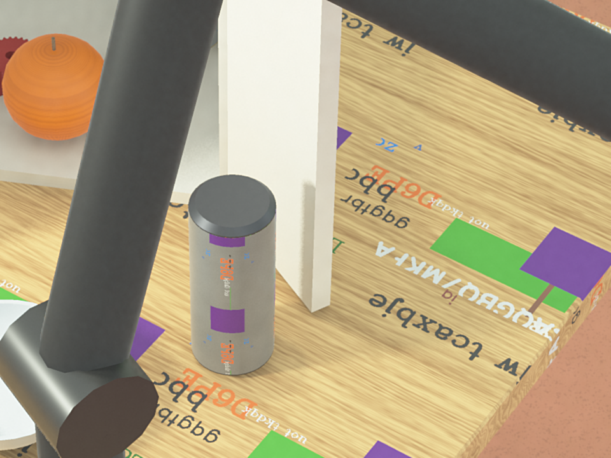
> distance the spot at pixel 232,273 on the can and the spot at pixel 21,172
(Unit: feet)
0.8 feet
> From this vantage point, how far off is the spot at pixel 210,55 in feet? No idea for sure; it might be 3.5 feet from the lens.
5.5 feet
